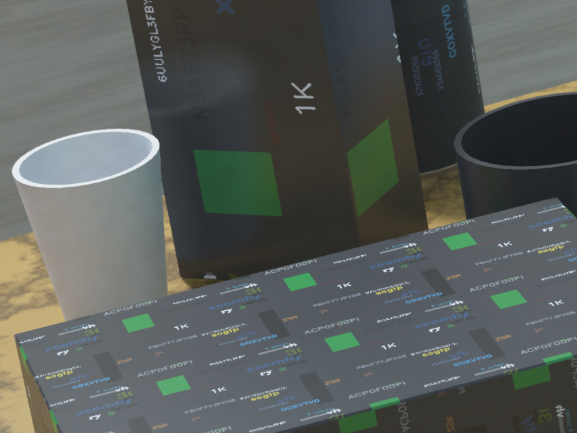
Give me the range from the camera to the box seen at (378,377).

It's 135 cm away.

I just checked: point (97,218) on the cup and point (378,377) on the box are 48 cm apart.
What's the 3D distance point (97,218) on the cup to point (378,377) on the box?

It comes to 48 cm.

